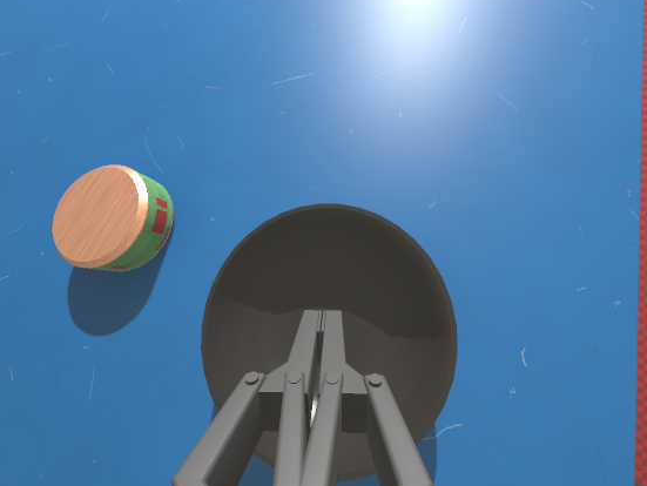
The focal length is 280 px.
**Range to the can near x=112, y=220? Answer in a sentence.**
It's 21.7 cm away.

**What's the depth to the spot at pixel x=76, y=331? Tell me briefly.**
Roughly 24.6 cm from the viewpoint.

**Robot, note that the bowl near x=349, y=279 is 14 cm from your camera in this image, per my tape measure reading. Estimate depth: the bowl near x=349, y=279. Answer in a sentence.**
I'll go with the given 14 cm.

